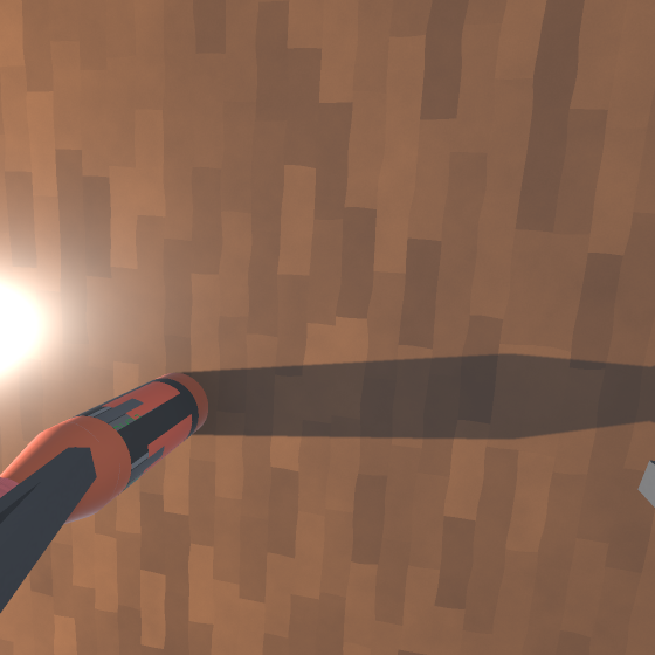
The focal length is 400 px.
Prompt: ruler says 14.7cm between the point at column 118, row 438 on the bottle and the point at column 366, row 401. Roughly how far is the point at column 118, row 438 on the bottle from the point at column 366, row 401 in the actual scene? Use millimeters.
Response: 147 millimetres

